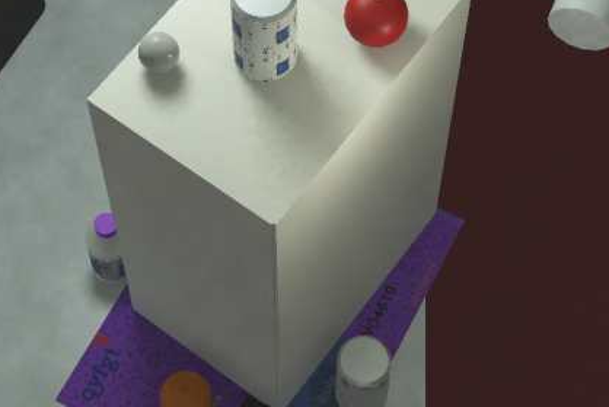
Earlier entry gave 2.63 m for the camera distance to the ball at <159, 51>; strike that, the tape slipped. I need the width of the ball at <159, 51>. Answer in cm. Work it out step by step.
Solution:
Distance ≈ 167.9 cm
Edge pixels: (139, 52), (178, 52)
Apparent size = 178 - 139 = 39 px
Focal length ≈ 1650 px
Real size = distance × apparent size / focal length = 167.9 × 39 / 1650 = 4.0 cm
